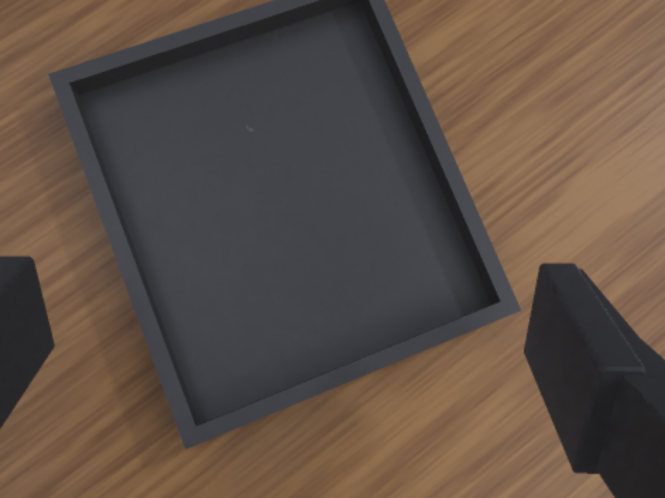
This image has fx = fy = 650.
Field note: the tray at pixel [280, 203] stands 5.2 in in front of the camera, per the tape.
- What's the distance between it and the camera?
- The tray at pixel [280, 203] sits 5.2 in from the camera.
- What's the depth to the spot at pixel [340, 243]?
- Measured from the camera, the spot at pixel [340, 243] is 5.2 in away.
